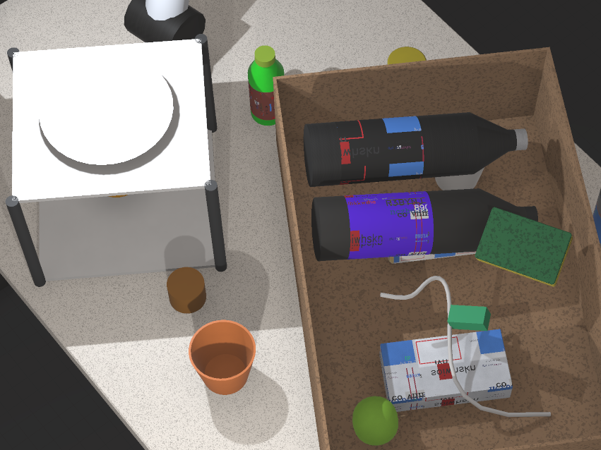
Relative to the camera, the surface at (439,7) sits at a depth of 3.43 metres.
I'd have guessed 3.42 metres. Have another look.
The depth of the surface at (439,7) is 3.43 metres.
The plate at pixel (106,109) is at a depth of 2.09 metres.
